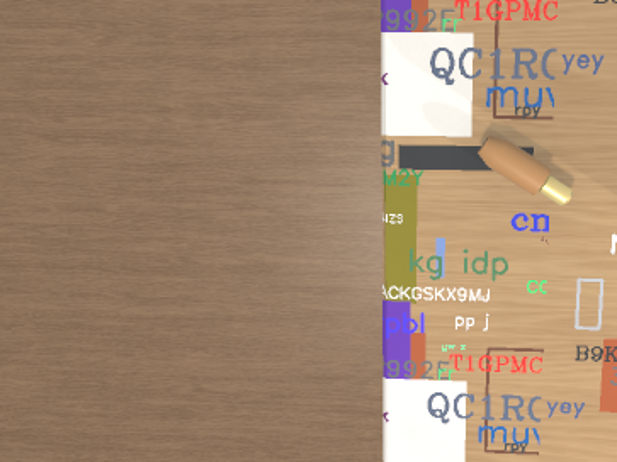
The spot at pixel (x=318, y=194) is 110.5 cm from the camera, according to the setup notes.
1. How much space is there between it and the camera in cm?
110.5 cm
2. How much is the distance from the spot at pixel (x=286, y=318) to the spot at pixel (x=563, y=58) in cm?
88.6 cm
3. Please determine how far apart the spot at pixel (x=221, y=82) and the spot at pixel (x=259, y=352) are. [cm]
35.4 cm
